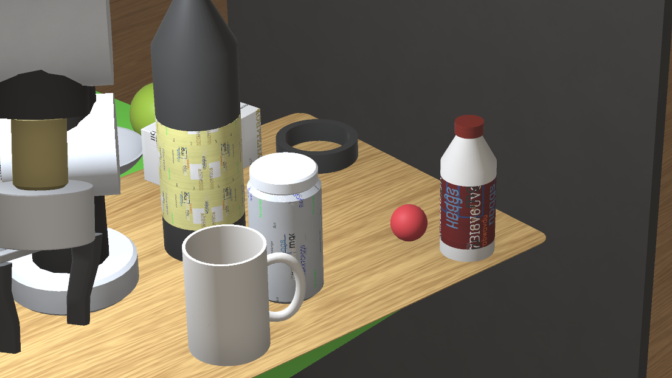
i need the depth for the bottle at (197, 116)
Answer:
about 1.86 meters
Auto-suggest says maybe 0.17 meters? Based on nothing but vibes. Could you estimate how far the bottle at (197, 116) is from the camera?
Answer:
about 1.86 meters
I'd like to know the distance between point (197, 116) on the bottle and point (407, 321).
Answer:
about 0.82 meters
